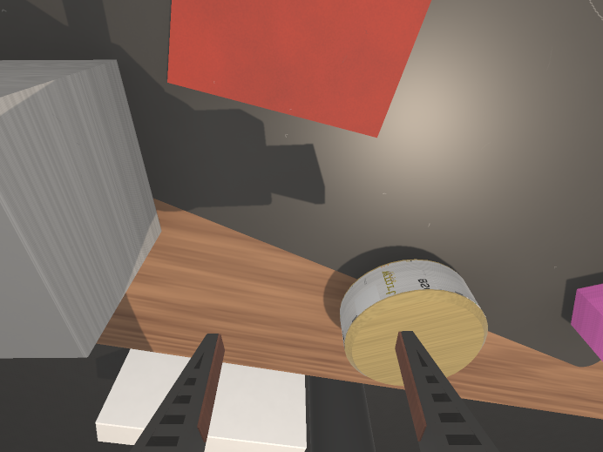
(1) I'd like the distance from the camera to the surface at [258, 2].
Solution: Roughly 139mm.
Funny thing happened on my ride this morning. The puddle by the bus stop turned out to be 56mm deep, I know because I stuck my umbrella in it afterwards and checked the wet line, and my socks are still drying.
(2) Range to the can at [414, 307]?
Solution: Roughly 188mm.
